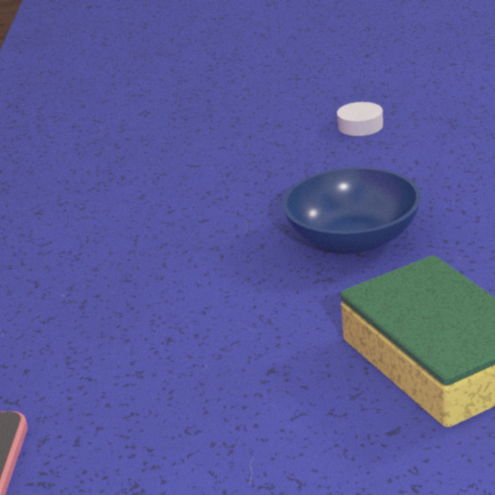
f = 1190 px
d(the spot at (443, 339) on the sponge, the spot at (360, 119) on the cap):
33 cm.
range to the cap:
91 cm.
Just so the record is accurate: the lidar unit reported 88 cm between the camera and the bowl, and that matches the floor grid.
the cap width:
4 cm.
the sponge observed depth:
68 cm.
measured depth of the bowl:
88 cm.
